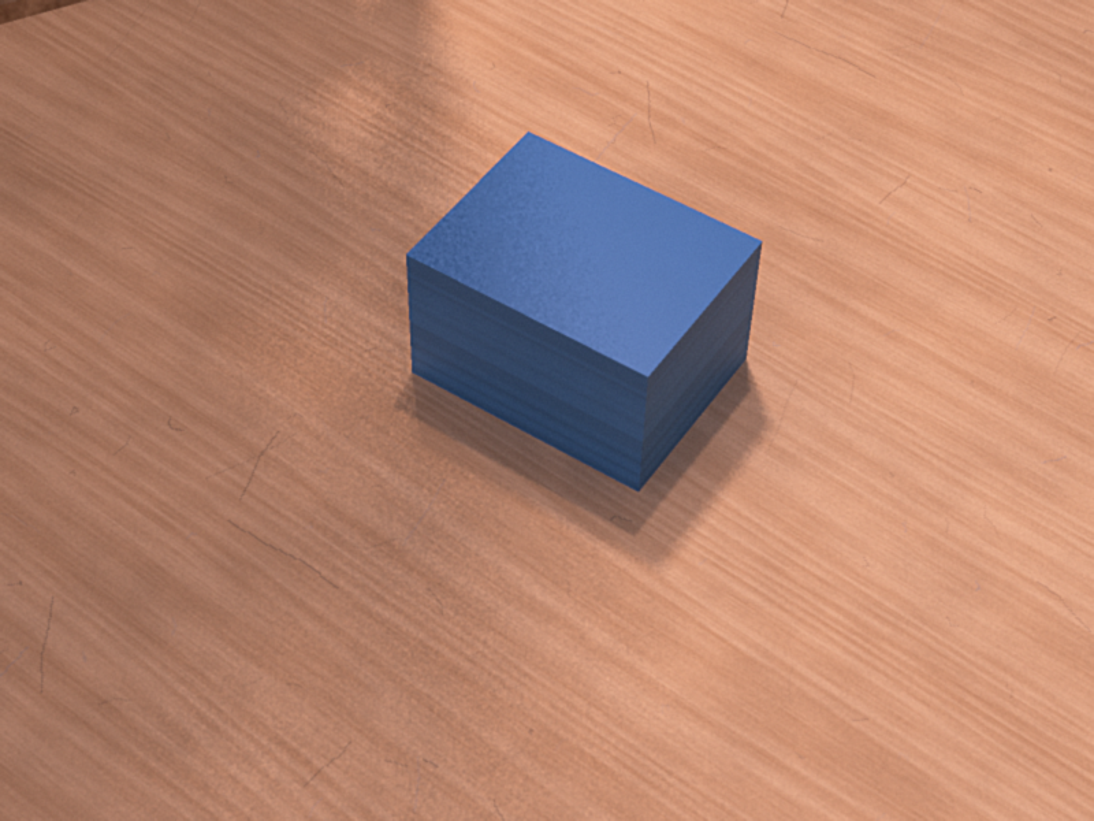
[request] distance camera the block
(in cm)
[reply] 40.8 cm.
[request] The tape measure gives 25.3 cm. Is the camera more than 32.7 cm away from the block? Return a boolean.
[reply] False
